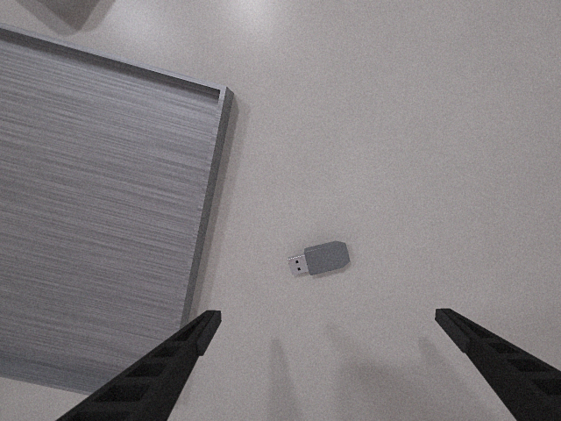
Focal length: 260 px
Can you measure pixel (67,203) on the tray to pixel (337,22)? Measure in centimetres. 20.6 cm
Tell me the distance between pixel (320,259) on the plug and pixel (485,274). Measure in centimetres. 11.9 cm
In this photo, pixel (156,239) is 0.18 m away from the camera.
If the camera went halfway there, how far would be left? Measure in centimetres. 9 cm
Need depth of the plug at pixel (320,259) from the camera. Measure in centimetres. 16.5 cm
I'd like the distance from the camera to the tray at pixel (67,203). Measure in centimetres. 18.2 cm
